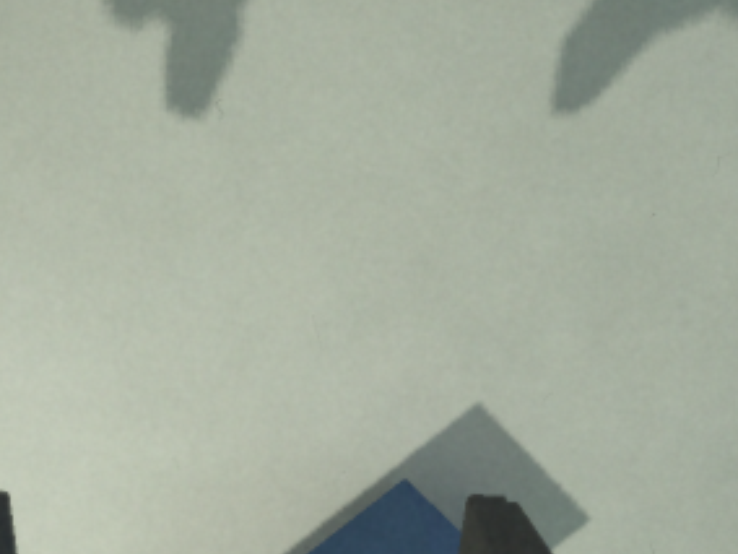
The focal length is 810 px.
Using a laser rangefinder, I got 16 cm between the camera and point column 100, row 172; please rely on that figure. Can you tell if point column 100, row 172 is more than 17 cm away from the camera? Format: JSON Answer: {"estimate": false}
